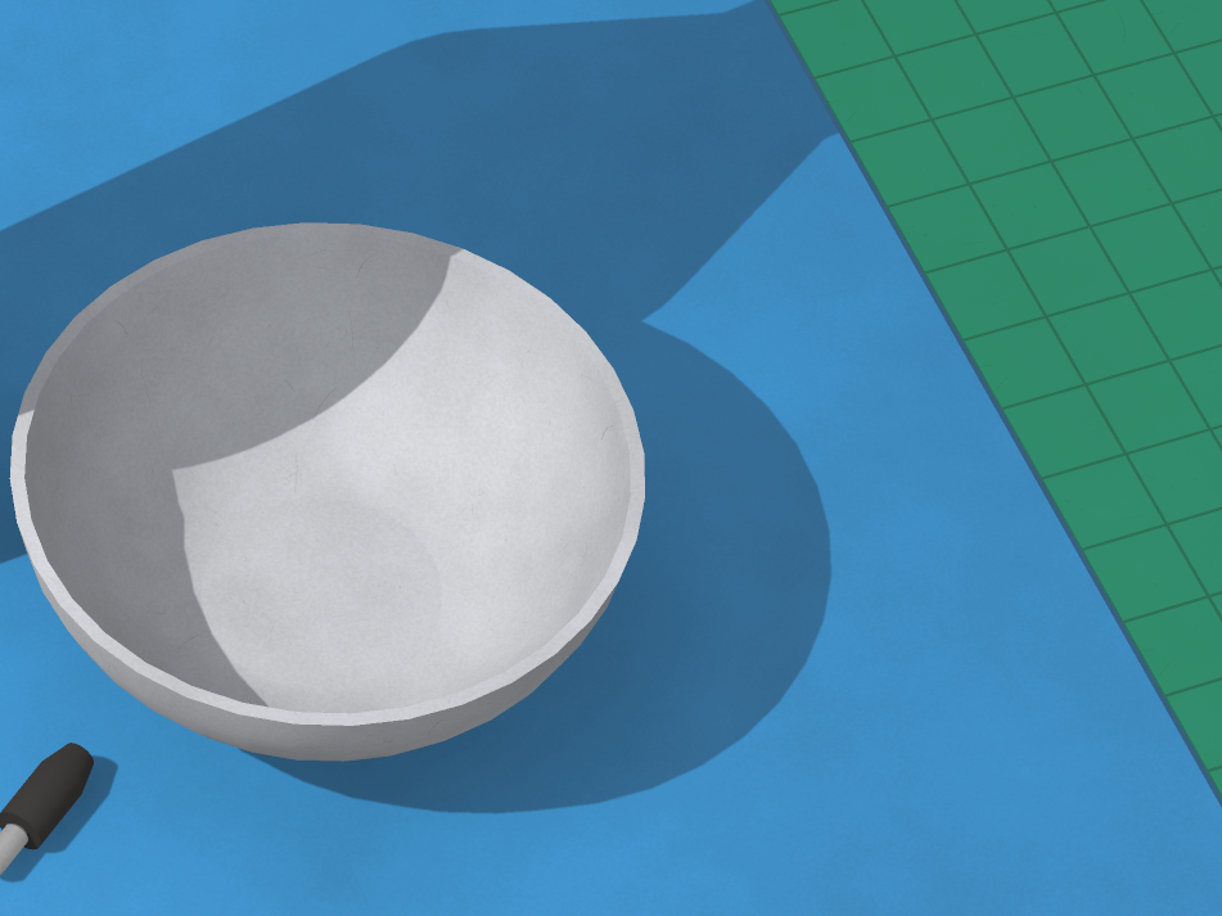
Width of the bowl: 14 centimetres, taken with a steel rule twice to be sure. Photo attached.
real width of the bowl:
14 centimetres.
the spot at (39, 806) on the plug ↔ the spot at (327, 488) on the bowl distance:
11.4 centimetres.
